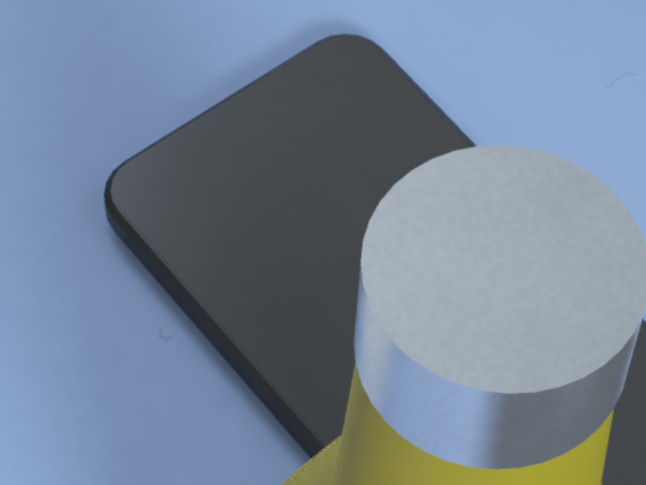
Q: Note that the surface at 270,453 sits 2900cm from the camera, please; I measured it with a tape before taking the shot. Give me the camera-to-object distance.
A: Roughly 51.3cm. The 2900cm figure must have the wrong number or unit.
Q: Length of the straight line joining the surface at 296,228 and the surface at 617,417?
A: 7.7cm
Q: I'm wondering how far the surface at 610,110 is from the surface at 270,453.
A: 11.2cm
